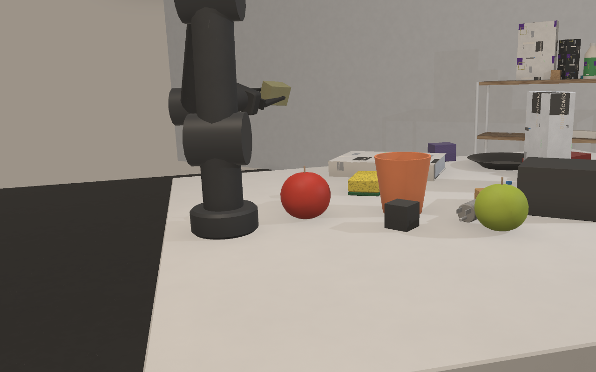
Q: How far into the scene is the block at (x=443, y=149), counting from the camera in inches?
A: 47.4 inches
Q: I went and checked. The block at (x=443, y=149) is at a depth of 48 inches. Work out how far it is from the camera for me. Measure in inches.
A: 48 inches
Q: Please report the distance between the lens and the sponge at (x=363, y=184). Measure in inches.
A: 35.8 inches
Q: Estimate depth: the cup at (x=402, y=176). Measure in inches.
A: 29.5 inches
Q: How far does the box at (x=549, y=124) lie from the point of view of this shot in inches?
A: 33.3 inches
